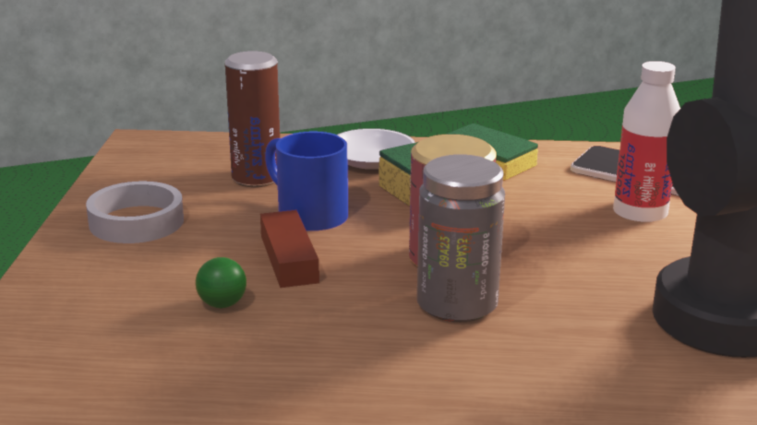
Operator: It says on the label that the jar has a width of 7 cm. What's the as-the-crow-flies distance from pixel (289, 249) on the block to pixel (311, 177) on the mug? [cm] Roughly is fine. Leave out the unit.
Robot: 10
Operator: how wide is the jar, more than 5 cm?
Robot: Yes.
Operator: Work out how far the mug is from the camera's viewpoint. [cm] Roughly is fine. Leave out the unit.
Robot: 108
